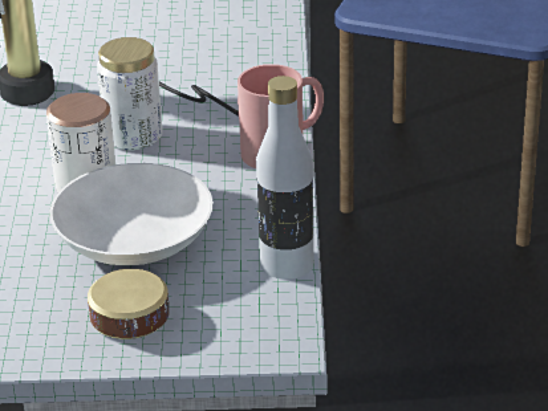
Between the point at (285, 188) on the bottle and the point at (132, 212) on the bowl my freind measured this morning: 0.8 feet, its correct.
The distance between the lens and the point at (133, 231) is 6 feet.
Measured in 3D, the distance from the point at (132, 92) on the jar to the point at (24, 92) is 0.6 feet.
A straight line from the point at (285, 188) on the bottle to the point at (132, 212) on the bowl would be 0.8 feet long.
